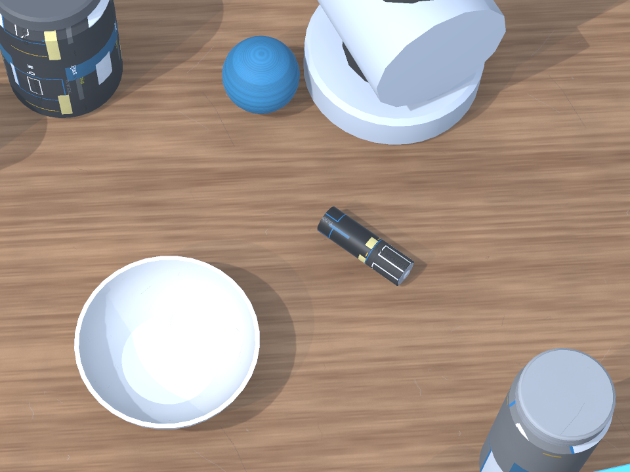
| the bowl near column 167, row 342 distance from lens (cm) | 100.5 |
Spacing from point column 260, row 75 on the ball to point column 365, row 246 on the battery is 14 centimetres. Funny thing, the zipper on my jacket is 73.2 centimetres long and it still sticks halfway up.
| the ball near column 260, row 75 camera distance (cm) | 101.8 |
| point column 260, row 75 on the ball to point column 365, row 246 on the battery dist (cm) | 14 |
